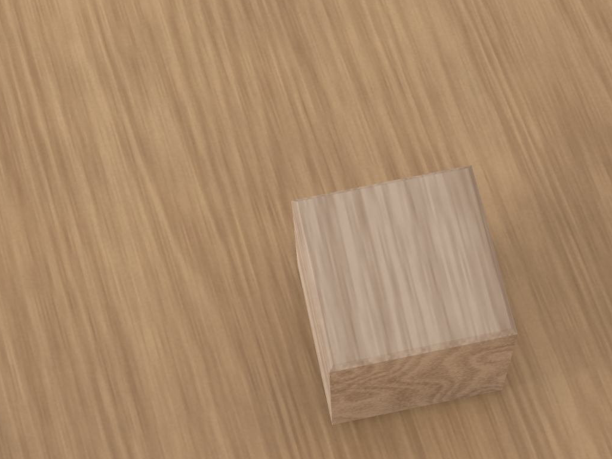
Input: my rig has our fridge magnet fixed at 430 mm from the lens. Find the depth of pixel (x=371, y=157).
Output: 396 mm
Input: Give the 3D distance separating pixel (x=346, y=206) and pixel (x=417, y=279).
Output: 23 mm
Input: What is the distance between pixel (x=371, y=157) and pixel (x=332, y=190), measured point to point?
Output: 13 mm
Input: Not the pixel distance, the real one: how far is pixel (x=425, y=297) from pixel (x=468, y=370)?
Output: 24 mm
